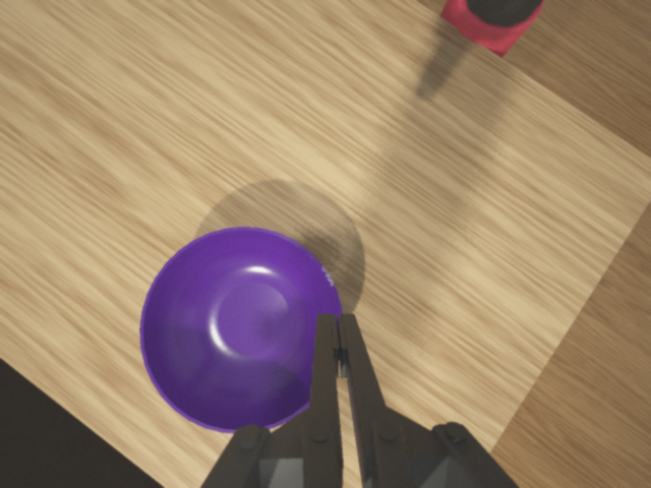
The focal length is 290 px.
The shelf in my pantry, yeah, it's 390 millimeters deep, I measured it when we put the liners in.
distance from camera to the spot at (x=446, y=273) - 289 millimeters
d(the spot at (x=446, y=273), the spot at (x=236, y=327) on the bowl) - 208 millimeters
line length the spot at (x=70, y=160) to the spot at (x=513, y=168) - 444 millimeters
